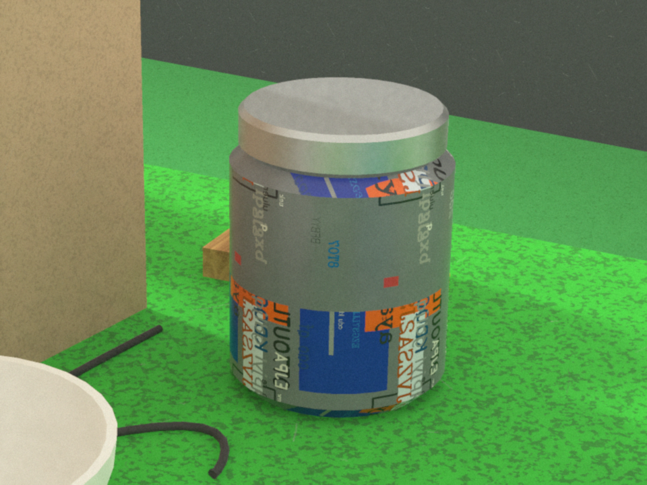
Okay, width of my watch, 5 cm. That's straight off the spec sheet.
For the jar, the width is 8 cm.
